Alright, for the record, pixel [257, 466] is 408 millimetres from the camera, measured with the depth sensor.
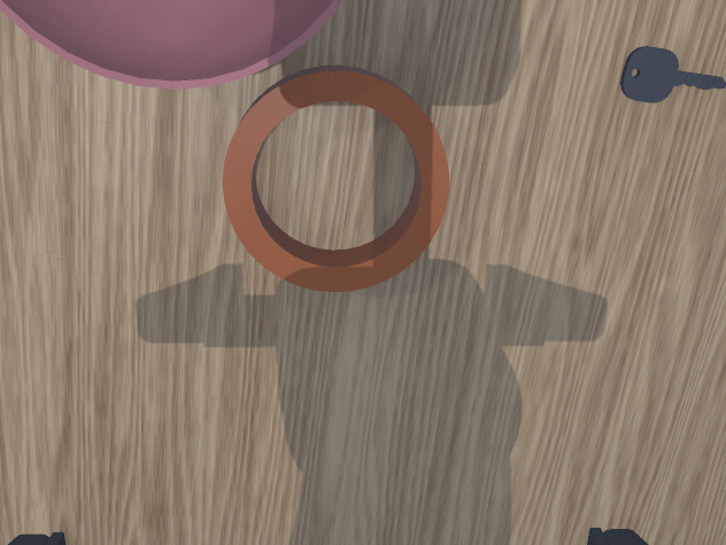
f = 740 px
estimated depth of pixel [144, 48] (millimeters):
295
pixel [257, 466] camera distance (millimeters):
408
